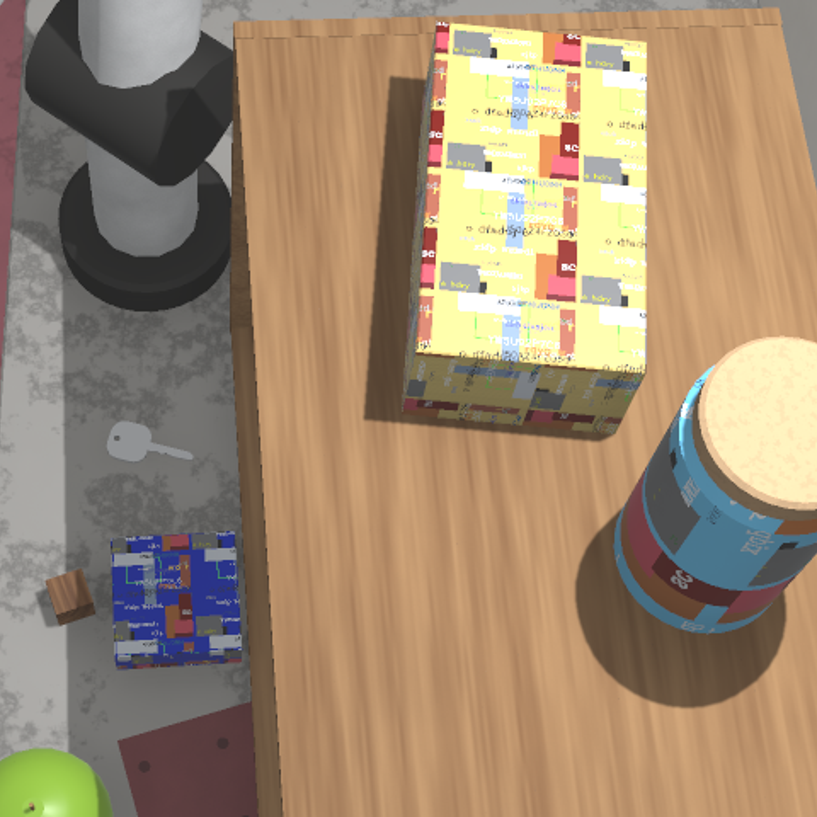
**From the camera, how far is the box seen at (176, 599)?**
107.1 cm

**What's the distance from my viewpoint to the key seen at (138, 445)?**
113.8 cm

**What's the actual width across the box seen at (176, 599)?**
7.4 cm

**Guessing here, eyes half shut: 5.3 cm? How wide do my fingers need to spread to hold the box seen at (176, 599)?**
7.4 cm

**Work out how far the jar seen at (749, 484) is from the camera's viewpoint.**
63.7 cm

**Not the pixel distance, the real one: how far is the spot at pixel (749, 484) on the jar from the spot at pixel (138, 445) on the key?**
56.9 cm

